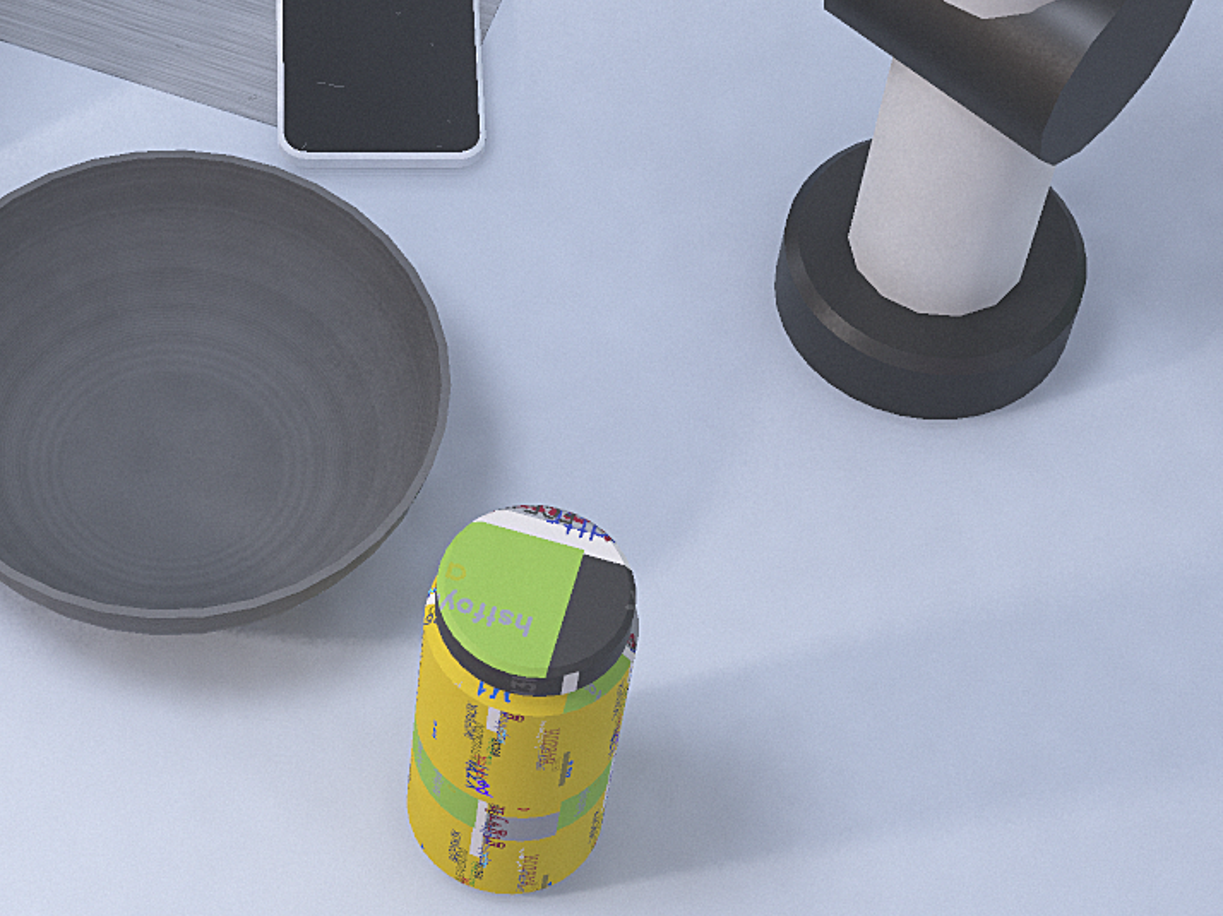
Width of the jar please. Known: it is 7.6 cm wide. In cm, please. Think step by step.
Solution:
Actual size = 7.6 cm (as stated)
So the width is 7.6 cm.
